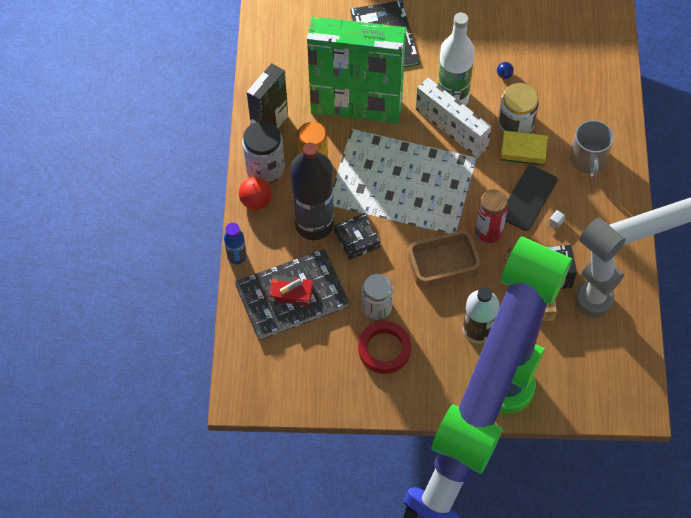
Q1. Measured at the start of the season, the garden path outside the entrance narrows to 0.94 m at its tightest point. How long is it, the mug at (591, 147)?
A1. Around 0.12 m, longest side.

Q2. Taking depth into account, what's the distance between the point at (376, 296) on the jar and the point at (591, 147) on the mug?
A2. Estimated: 0.66 m.

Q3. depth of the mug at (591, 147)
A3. Maybe 3.21 m.

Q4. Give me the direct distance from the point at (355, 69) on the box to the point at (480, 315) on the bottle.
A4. approx 0.63 m

